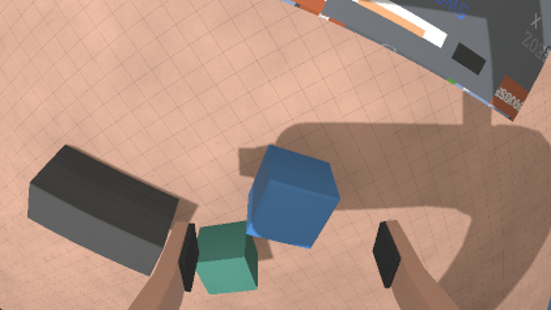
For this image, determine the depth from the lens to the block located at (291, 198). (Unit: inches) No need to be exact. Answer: about 6 in
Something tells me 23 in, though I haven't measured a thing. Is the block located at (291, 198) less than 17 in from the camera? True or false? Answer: true
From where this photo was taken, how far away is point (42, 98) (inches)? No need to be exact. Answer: about 7 in
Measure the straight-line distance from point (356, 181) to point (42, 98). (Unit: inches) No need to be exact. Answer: about 8 in
